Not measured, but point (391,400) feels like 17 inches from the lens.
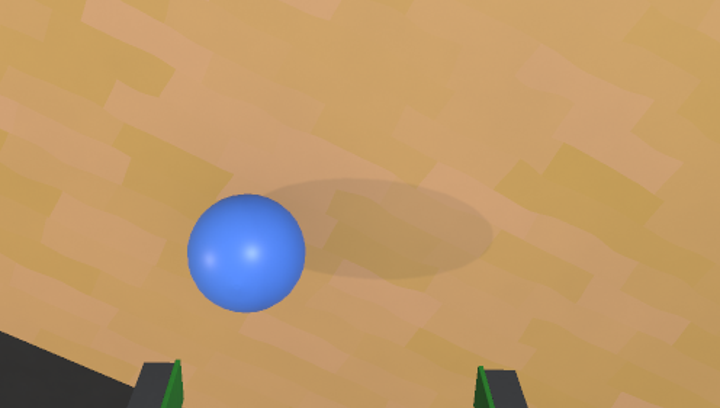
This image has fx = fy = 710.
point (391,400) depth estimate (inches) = 13
